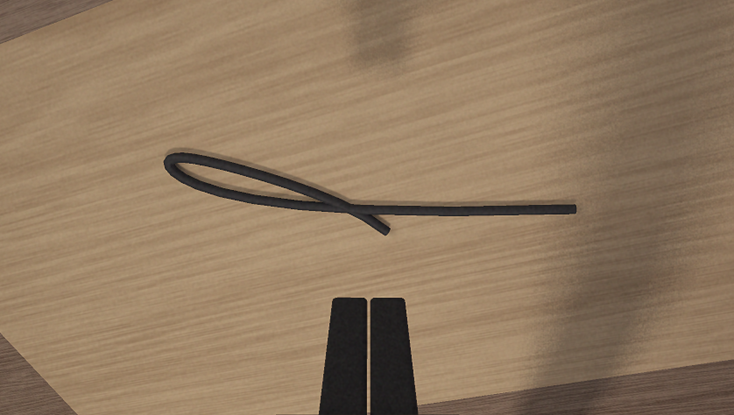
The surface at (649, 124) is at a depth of 23.3 cm.
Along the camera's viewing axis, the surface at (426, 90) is 23.2 cm out.
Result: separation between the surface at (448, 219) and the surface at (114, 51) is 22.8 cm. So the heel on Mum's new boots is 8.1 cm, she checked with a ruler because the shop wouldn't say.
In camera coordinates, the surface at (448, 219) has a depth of 28 cm.
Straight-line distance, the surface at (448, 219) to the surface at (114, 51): 22.8 cm.
